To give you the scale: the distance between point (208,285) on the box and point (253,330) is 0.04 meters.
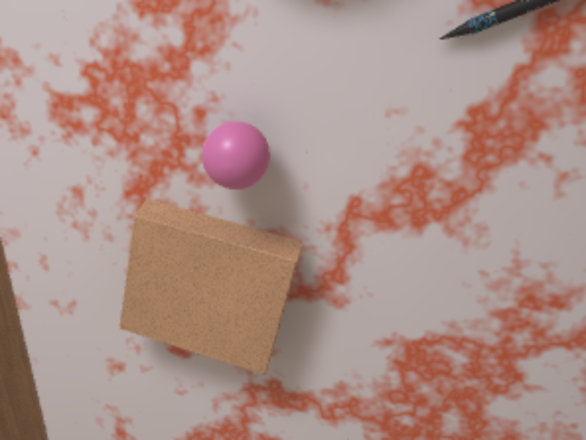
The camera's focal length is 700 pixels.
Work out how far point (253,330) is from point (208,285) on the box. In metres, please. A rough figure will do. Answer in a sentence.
The segment joining point (208,285) on the box and point (253,330) has a length of 0.04 meters.
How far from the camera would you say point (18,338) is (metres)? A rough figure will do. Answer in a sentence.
Along the camera's viewing axis, point (18,338) is 1.67 meters out.
